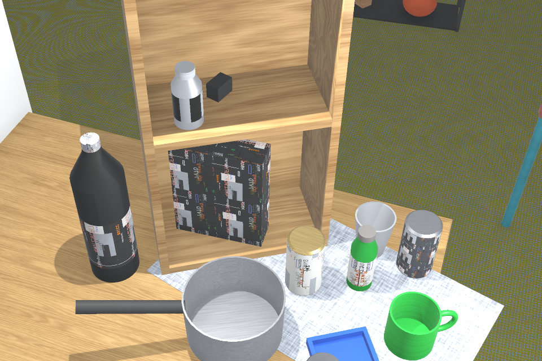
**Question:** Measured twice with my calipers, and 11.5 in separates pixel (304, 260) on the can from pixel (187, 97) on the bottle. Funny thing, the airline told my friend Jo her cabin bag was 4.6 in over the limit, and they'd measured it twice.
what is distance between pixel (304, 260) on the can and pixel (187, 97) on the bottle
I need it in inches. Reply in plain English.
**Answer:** The straight-line distance between pixel (304, 260) on the can and pixel (187, 97) on the bottle is 11.5 in.

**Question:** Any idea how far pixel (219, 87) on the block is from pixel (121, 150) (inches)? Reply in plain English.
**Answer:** Straight-line distance, pixel (219, 87) on the block to pixel (121, 150): 15.6 in.

